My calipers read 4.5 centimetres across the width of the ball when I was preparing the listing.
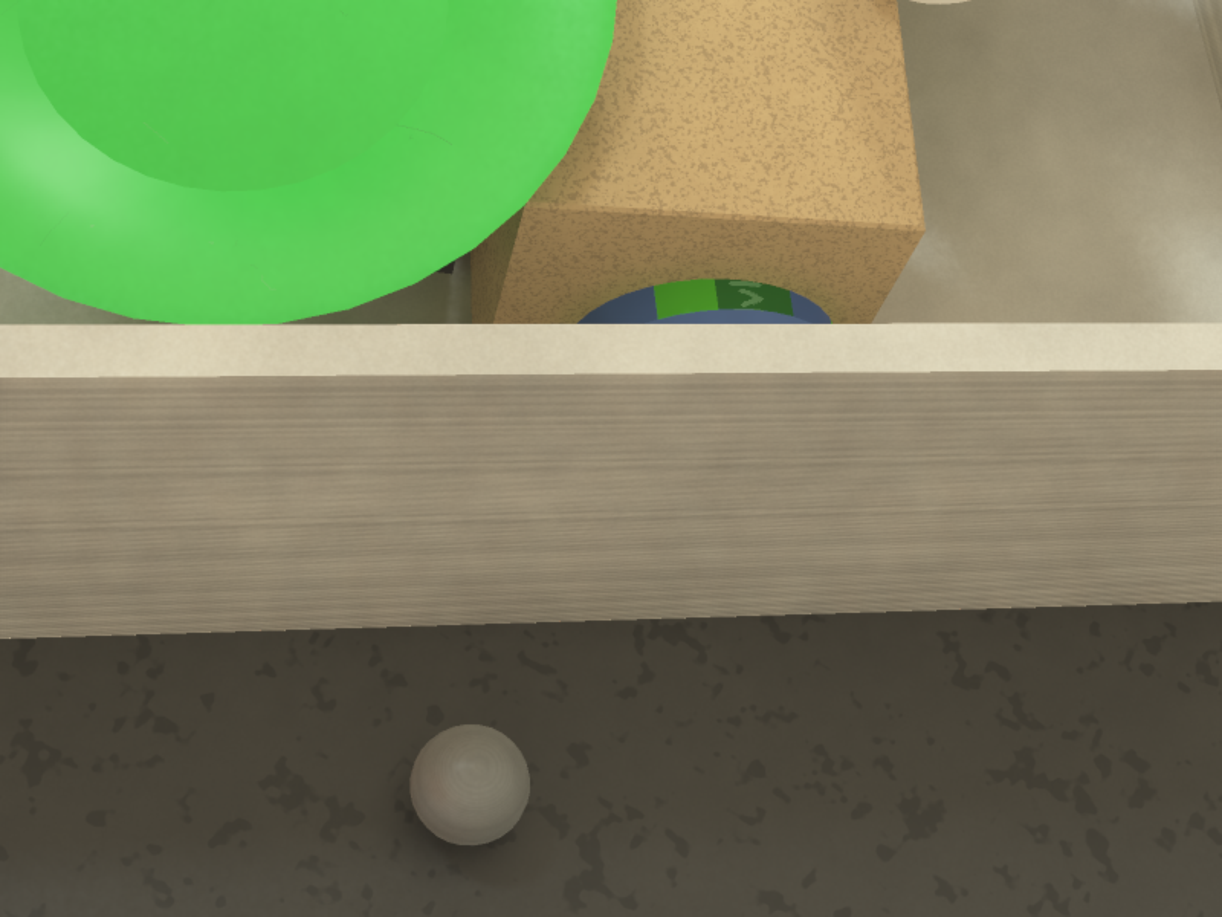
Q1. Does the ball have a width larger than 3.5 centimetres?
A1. yep

